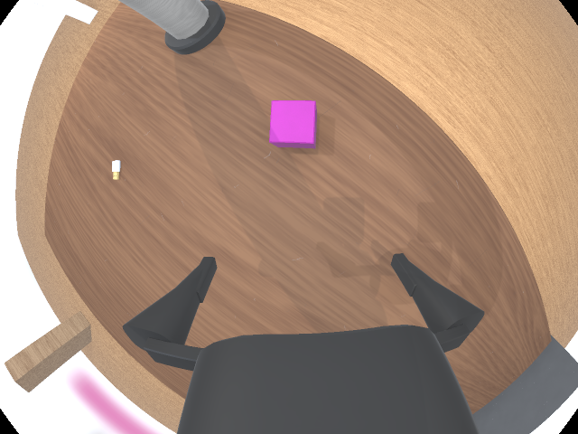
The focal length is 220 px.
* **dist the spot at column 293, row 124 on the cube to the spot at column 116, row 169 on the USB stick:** 284 mm
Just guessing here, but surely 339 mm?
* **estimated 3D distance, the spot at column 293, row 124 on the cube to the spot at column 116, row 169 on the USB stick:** 284 mm
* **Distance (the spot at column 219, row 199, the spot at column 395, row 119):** 217 mm
